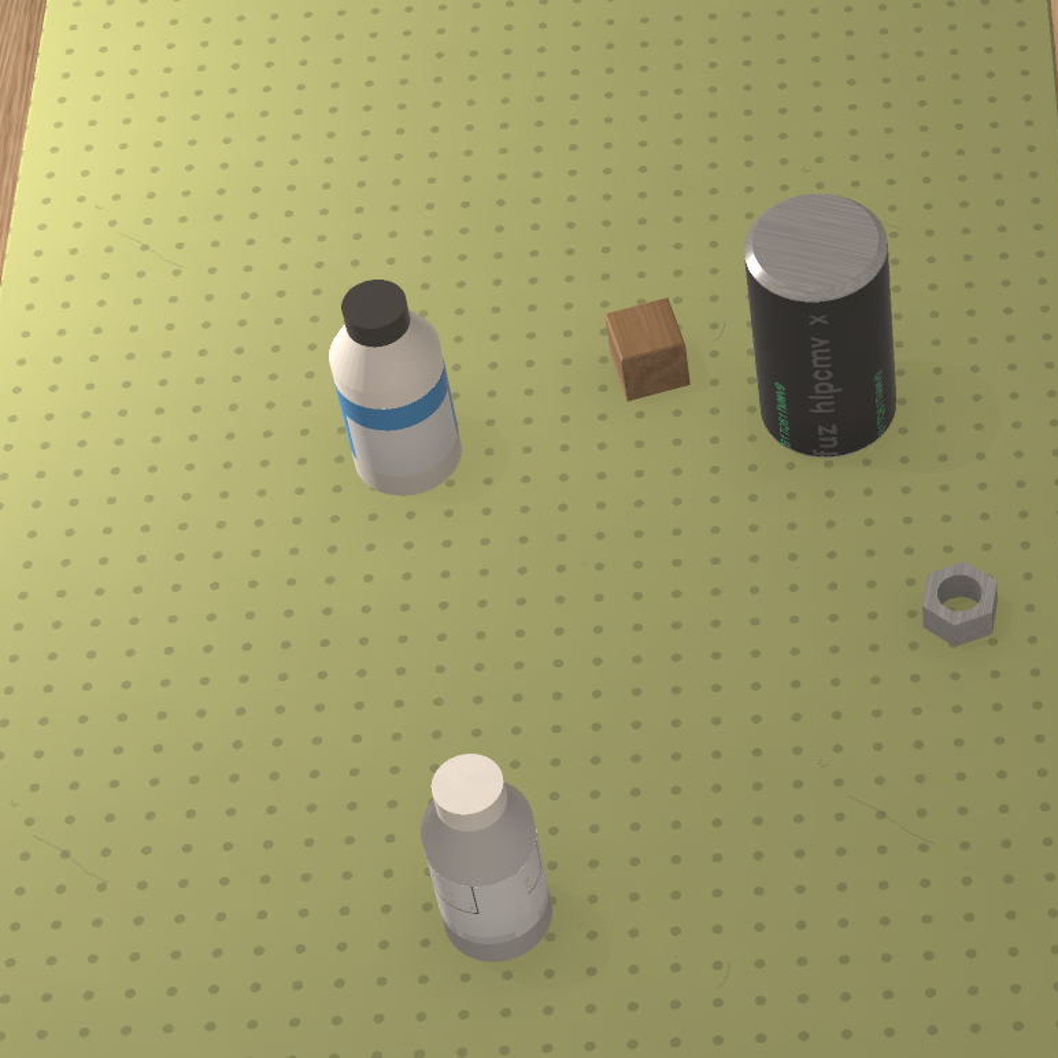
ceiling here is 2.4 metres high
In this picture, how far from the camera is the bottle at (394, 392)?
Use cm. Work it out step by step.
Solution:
True size ≈ 5.1 cm
Endpoints: (338, 400), (446, 374)
Apparent size = sqrt((446 - 338)^2 + (400 - 374)^2) = 111 px
Focal length ≈ 3550 px
Depth = focal length * true size / apparent size = 3550 * 5.1 / 111 = 163.1 cm
